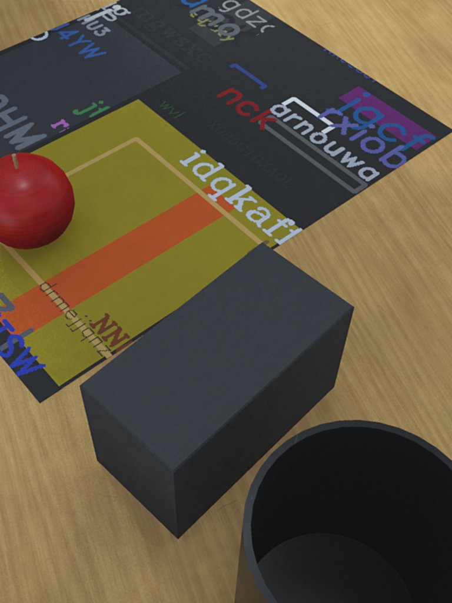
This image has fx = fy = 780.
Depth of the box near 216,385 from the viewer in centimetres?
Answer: 36.1
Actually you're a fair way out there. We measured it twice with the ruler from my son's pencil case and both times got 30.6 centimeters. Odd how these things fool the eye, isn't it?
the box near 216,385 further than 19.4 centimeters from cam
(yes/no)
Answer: yes
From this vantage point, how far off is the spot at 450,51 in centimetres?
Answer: 56.2
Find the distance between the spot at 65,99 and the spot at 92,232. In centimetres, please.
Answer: 12.4
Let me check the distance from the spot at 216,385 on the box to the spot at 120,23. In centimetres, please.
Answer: 36.6
